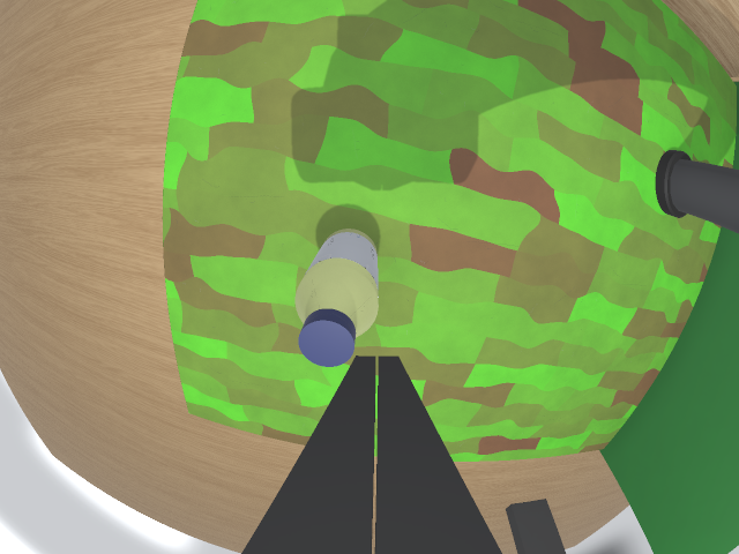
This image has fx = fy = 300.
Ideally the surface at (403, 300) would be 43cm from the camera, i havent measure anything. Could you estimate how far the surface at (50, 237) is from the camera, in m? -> 1.005 meters.
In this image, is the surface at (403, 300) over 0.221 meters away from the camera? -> Yep.
